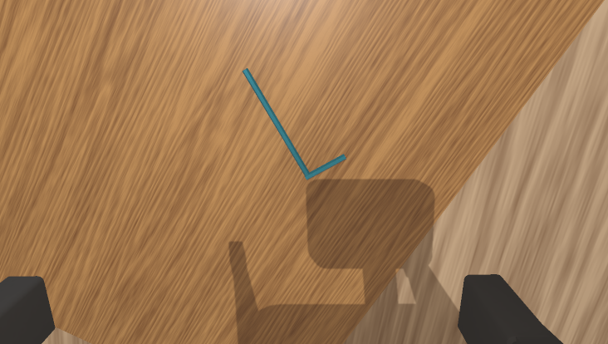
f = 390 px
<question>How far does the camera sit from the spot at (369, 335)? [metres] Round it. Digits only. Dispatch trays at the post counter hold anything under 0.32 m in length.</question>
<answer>0.26</answer>
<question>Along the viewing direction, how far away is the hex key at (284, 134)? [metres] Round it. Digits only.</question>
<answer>0.21</answer>
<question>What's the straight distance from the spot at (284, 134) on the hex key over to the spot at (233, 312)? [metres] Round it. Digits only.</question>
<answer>0.12</answer>
